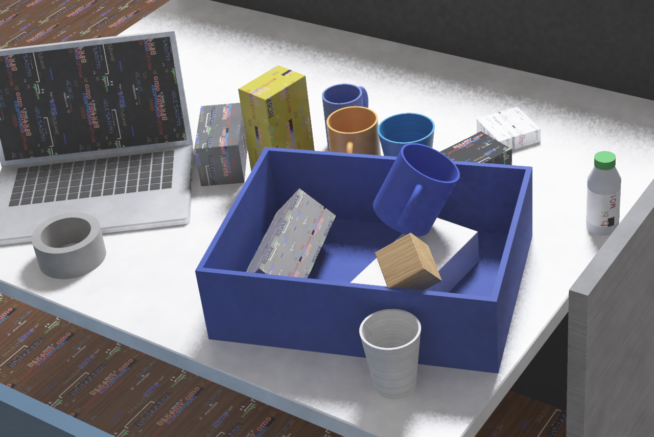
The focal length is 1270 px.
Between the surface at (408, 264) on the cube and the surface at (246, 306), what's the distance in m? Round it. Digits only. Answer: 0.2
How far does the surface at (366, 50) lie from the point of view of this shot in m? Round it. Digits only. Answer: 2.4
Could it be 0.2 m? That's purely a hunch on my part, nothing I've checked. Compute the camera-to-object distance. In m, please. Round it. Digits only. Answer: 2.4
